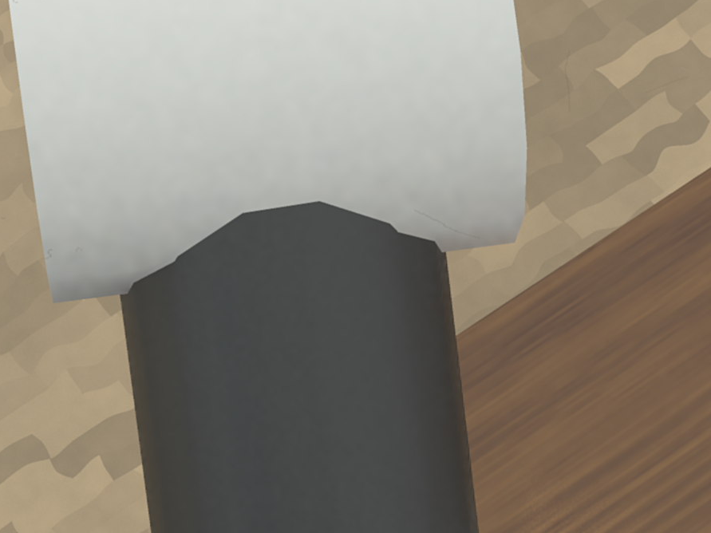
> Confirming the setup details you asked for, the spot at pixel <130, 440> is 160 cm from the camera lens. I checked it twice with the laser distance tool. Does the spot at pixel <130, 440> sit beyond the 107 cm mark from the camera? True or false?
True
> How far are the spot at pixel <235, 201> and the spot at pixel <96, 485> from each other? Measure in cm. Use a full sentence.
Measured point to point, the spot at pixel <235, 201> and the spot at pixel <96, 485> are 109.7 cm apart.
